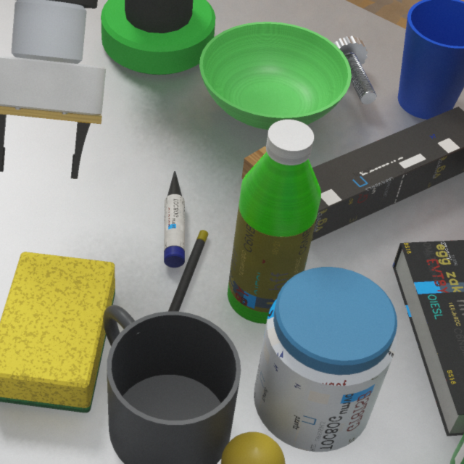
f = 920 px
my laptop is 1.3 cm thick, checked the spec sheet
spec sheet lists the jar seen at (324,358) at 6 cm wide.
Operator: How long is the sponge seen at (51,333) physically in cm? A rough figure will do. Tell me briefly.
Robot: The span of the sponge seen at (51,333) along its longest direction is 9 cm.
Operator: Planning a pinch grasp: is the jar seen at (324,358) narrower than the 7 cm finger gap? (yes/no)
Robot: yes
